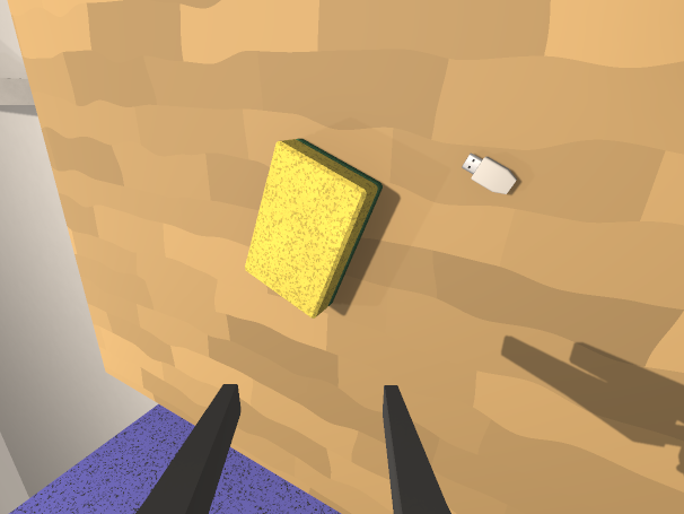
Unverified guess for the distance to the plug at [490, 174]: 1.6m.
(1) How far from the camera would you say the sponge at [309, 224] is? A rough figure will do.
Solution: ~0.22m
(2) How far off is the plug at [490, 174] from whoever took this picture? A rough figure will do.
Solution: ~0.18m
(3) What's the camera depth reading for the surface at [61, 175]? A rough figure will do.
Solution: ~0.38m
